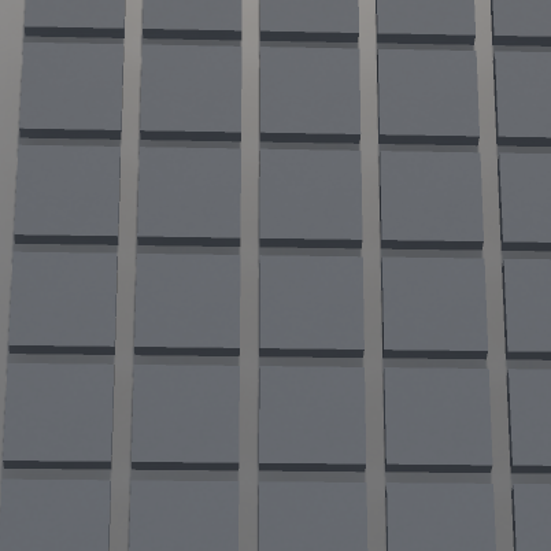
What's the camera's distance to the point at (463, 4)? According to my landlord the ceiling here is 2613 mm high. 454 mm
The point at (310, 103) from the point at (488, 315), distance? 45 mm
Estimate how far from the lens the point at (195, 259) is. 431 mm
